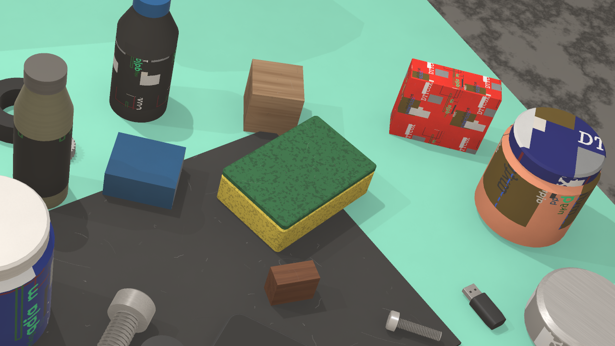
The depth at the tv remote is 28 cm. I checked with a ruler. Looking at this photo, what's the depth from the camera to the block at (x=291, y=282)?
The range from the camera to the block at (x=291, y=282) is 76 cm.
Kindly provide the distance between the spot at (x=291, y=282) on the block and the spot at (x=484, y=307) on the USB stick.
In the real scene, the spot at (x=291, y=282) on the block and the spot at (x=484, y=307) on the USB stick are separated by 16 cm, point to point.
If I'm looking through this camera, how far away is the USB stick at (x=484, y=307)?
The scene depth at the USB stick at (x=484, y=307) is 81 cm.
